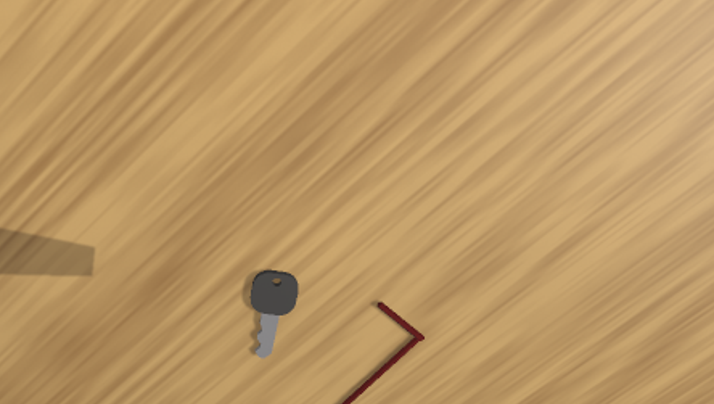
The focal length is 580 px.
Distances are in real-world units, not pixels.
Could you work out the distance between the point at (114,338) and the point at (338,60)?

15.5 cm

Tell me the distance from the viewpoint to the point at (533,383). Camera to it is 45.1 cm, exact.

45.1 cm

